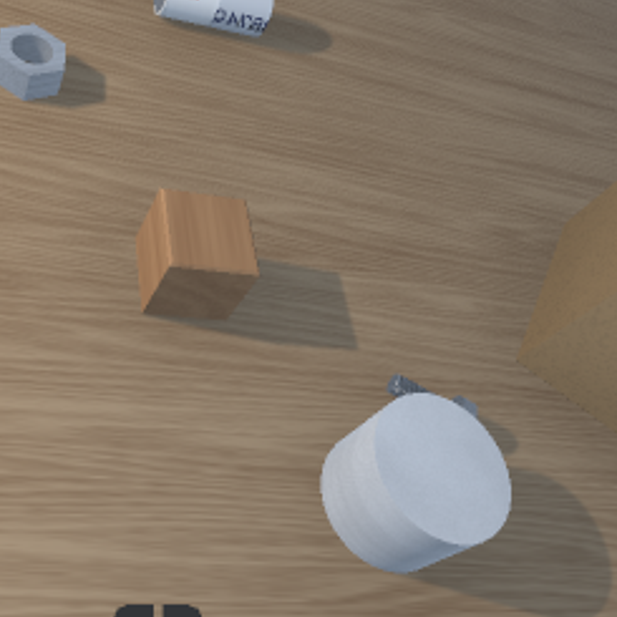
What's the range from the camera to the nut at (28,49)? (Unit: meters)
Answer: 0.29 m
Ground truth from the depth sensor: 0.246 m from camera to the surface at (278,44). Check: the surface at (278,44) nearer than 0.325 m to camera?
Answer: yes
